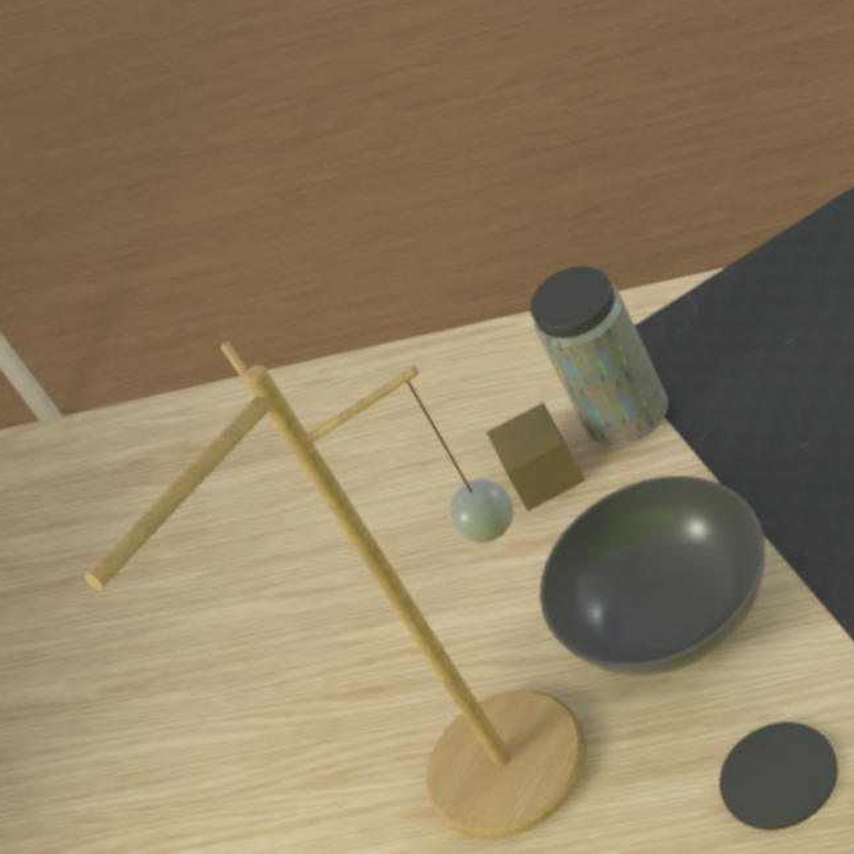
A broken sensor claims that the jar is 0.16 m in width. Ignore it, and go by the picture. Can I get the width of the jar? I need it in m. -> approximately 0.07 m
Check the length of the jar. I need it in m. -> approximately 0.16 m
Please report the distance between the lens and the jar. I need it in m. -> approximately 1.88 m
